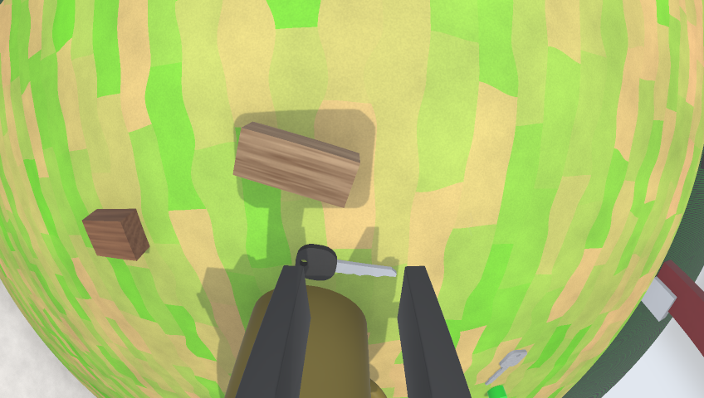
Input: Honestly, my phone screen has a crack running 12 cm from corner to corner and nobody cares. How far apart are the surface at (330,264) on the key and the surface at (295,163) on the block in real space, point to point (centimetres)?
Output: 5.5 cm.
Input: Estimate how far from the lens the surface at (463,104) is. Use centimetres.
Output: 10.1 cm.
